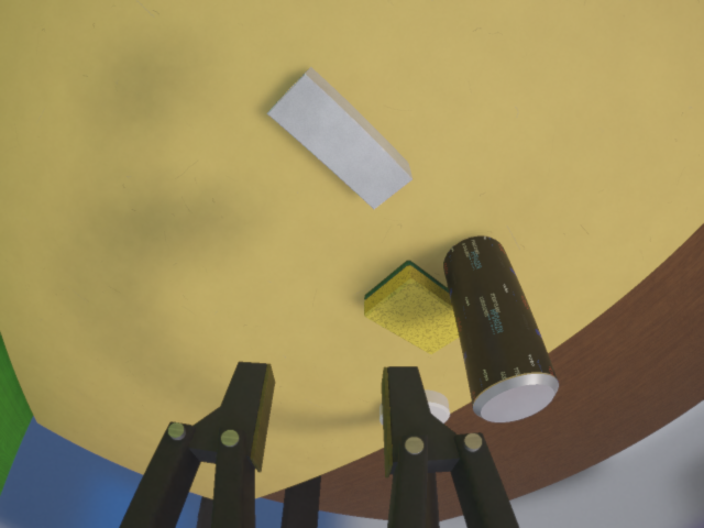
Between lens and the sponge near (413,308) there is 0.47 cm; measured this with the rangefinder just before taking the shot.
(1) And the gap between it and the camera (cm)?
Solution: Roughly 29 cm. The 0.47 cm figure must have the wrong number or unit.
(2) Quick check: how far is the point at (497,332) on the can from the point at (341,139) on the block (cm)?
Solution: approximately 14.4 cm
